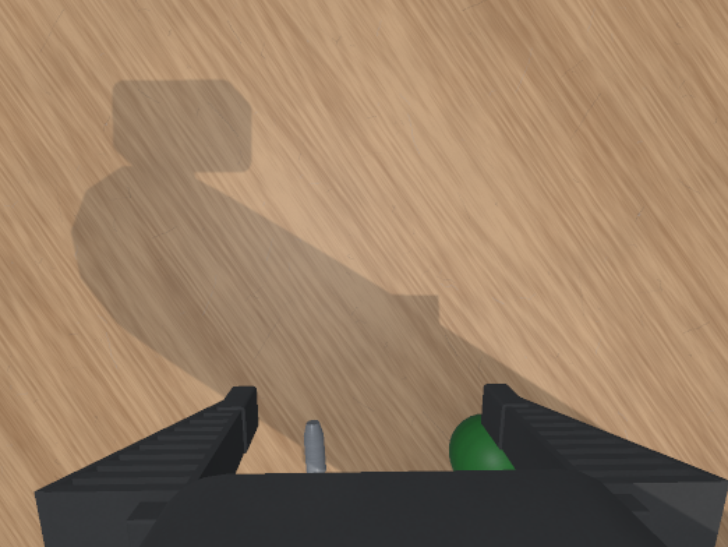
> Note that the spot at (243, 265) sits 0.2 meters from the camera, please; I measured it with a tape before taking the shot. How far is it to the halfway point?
0.1 meters
